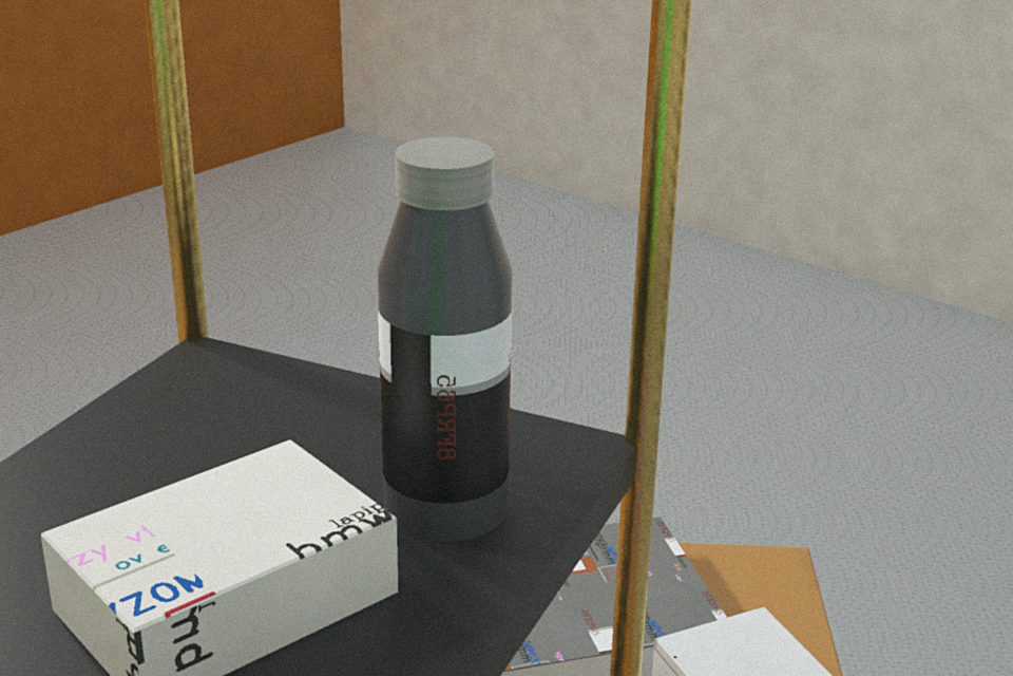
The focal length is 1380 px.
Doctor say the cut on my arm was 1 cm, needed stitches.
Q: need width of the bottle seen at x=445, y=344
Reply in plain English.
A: Around 4.2 cm, I'd say.
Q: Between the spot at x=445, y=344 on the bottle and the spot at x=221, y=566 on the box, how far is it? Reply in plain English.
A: It comes to 9.4 cm.
